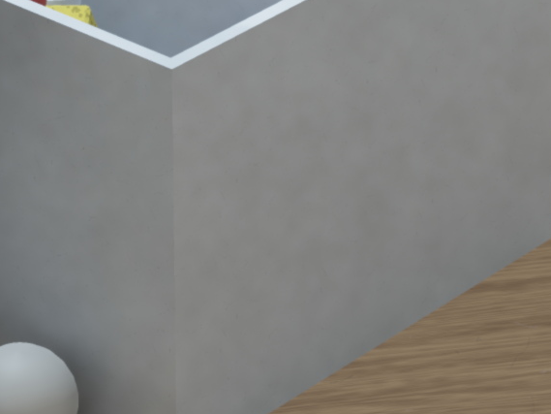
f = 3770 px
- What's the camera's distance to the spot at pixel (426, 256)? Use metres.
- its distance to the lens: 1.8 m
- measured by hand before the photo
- 1.8 m
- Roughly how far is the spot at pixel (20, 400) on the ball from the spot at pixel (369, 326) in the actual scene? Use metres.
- about 0.19 m
